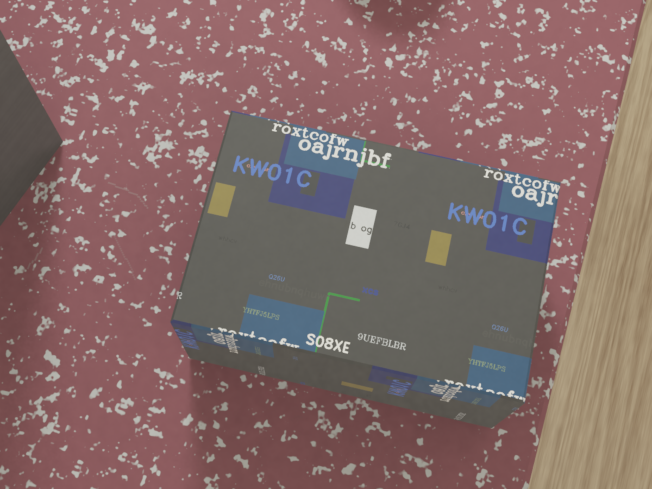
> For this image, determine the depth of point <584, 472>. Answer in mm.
Seen from the camera, point <584, 472> lies at a depth of 1088 millimeters.
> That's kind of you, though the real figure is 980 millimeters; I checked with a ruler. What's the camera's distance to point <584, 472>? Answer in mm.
The depth of point <584, 472> is 980 millimeters.
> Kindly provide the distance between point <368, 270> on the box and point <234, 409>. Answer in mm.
Going straight from point <368, 270> on the box to point <234, 409> covers 67 millimeters.
